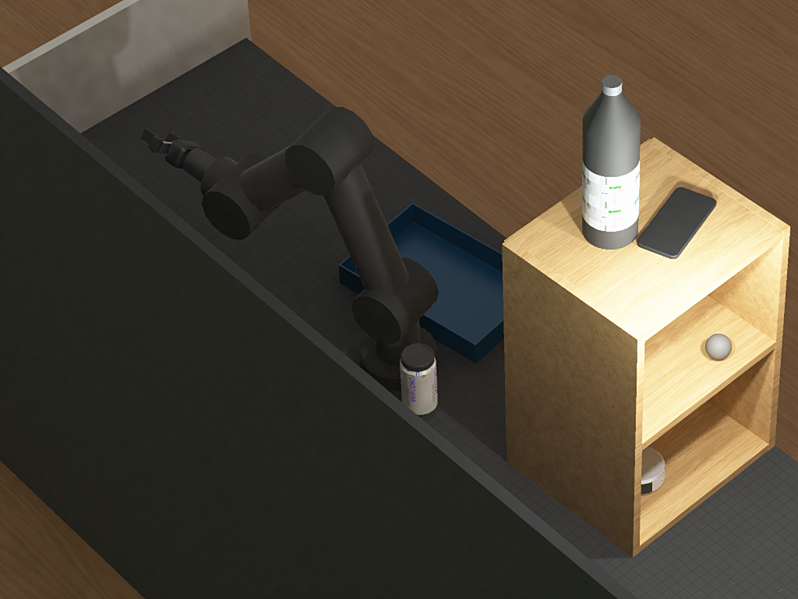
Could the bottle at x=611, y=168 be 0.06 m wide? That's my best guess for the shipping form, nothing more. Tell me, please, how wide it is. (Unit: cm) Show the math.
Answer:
Distance ~ 477.5 cm
Endpoints: (582, 162), (639, 162)
Size in the image = 639 - 582 = 57 px
Focal length ~ 3130 px
Physical size = distance * size in the image / focal length = 477.5 * 57 / 3130 = 8.7 cm
